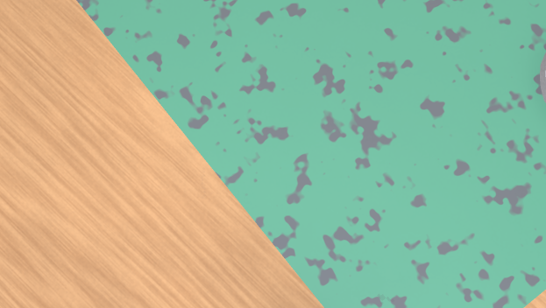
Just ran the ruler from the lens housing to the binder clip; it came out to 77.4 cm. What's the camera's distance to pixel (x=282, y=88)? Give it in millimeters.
It's roughly 148 millimeters from the lens.

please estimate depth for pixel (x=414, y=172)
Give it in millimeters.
About 145 millimeters.

